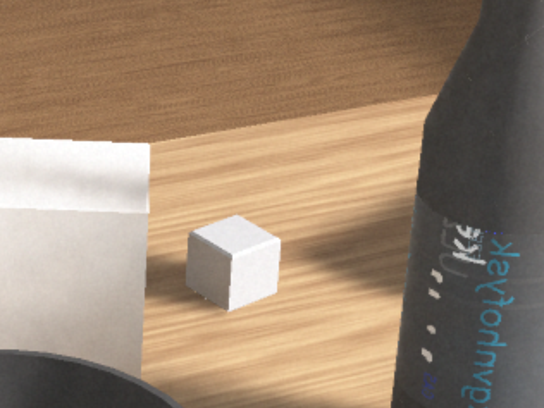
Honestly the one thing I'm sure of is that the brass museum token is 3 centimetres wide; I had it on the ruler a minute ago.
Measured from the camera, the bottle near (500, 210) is 68.1 centimetres away.
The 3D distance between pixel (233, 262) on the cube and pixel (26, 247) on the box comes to 13.4 centimetres.
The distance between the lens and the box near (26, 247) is 72.8 centimetres.
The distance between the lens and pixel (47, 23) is 337.8 centimetres.
